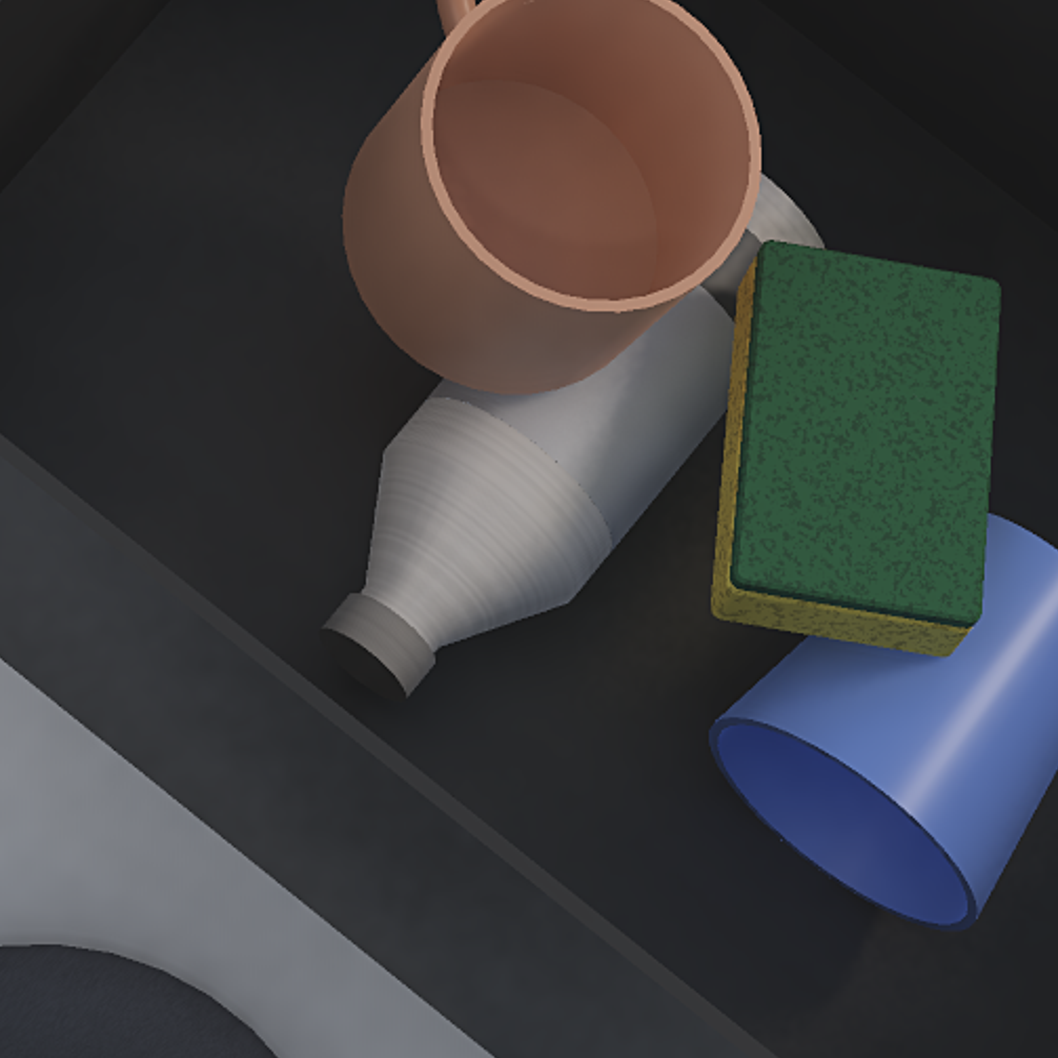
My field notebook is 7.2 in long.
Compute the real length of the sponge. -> Around 4.1 in, longest side.
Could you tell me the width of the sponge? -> Something like 2.7 in.
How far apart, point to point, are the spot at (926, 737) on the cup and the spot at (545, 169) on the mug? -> Roughly 7.2 in in a straight line.
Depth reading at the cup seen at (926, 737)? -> I'd say 43.6 in.
